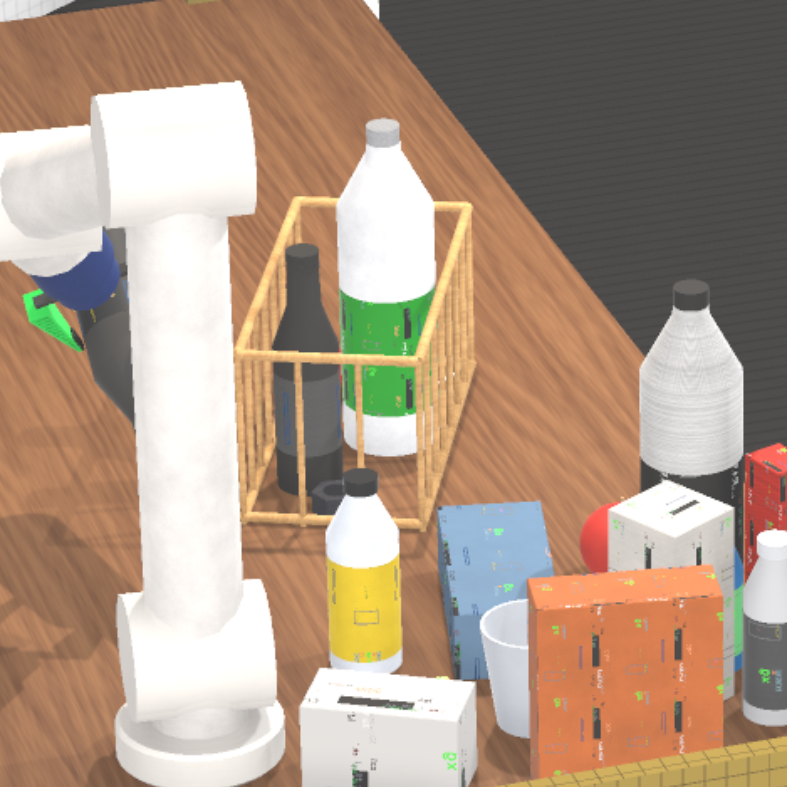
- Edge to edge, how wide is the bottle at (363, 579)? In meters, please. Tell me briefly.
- 0.06m wide.
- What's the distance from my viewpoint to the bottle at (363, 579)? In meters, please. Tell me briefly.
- Approximately 4.82m.
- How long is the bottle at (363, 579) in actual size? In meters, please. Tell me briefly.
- Roughly 0.18m.
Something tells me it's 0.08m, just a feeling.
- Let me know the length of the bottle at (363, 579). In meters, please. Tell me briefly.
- 0.18m, roughly.
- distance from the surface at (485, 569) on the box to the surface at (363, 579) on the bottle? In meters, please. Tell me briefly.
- About 0.13m.
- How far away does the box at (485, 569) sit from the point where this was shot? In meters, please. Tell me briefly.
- Somewhere near 4.9m.
